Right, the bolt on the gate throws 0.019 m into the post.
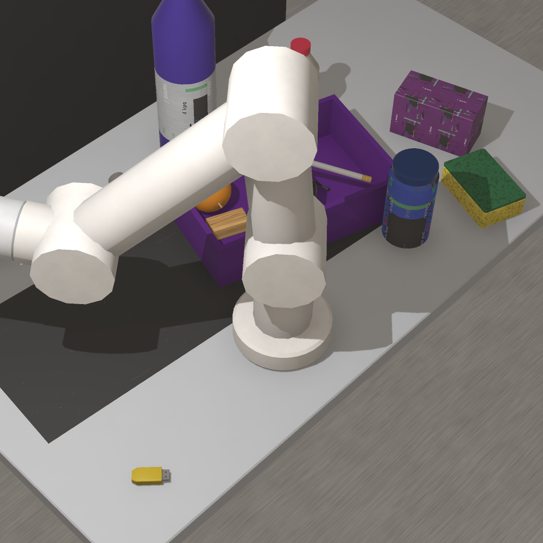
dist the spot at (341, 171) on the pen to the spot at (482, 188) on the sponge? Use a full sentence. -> The straight-line distance between the spot at (341, 171) on the pen and the spot at (482, 188) on the sponge is 0.21 m.
